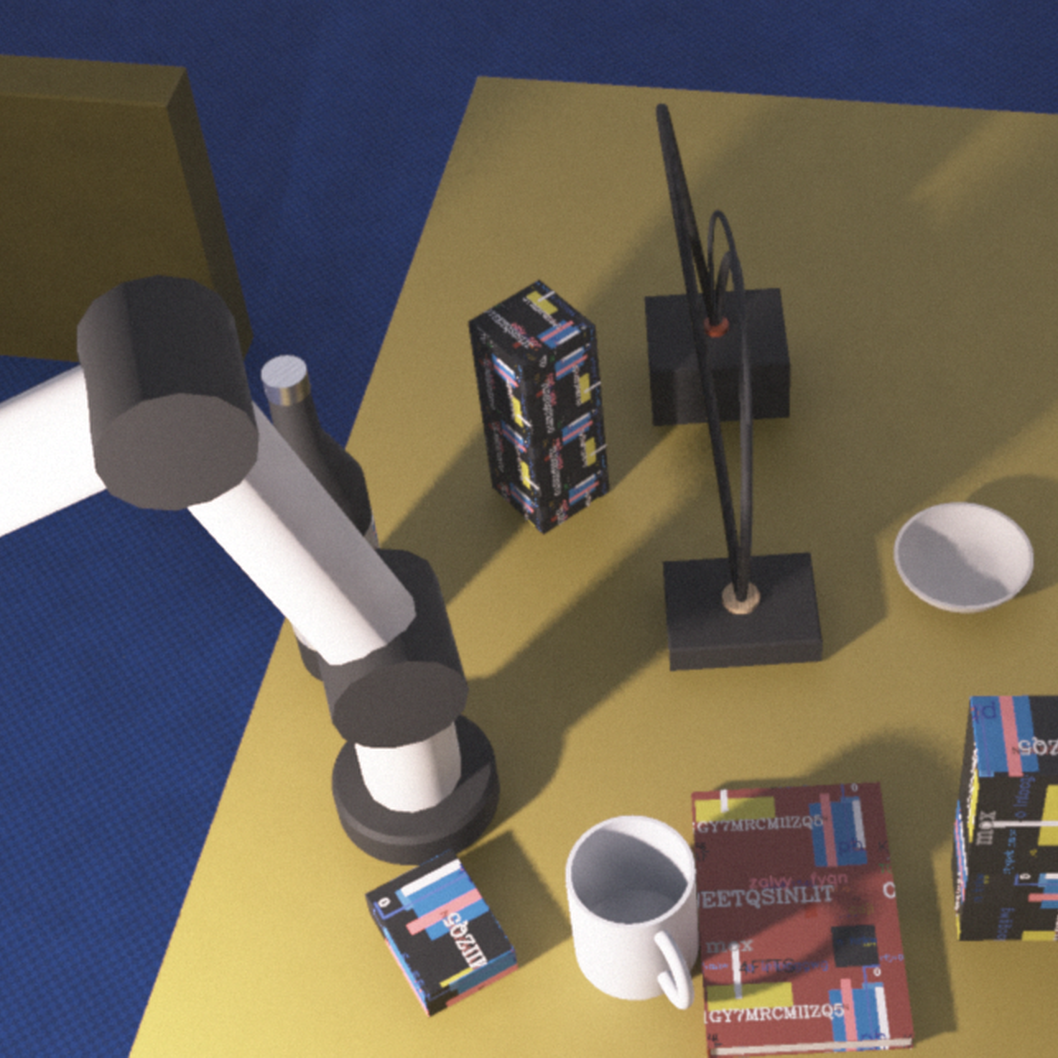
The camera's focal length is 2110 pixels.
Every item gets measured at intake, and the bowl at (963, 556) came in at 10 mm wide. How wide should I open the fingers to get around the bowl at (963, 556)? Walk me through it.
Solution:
10 mm can't be right, so I'll go by the picture.
Distance ~ 162.9 cm
Opposite edges: (895, 556), (1032, 556)
Apparent size = 1032 - 895 = 137 px
True size = distance * apparent size / focal length = 162.9 * 137 / 2110 = 10.6 cm
